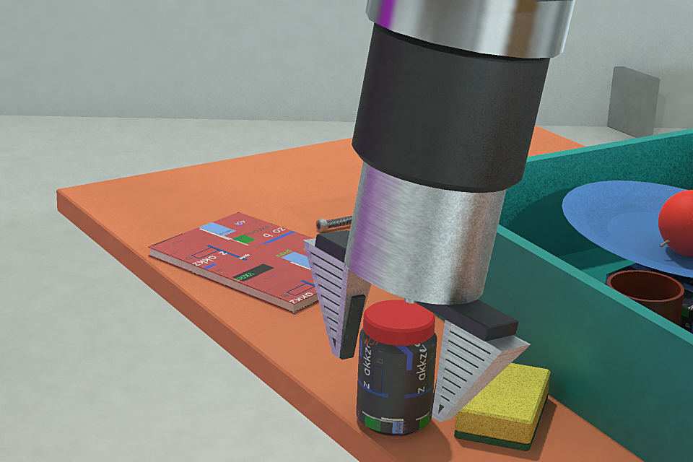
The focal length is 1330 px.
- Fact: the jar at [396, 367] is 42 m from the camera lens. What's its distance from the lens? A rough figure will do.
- That 42 m doesn't fit this picture. I'd estimate 42 inches.
